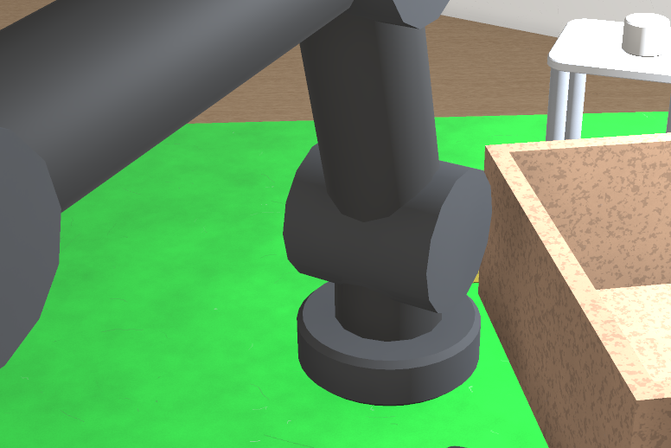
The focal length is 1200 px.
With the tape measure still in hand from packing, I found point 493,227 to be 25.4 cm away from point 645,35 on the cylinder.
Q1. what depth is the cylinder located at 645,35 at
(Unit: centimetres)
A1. 99 cm.

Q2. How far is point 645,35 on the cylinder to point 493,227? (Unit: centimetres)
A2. 25.4 cm.

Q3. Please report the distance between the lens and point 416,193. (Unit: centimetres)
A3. 74.2 cm.

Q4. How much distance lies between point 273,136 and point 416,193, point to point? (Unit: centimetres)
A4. 46.8 cm.

